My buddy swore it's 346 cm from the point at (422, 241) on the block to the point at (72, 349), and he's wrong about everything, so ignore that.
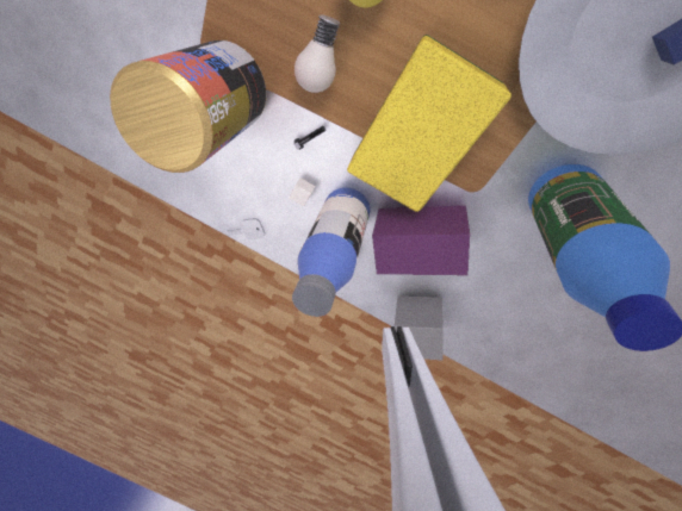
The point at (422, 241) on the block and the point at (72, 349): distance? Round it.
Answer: 280 cm.
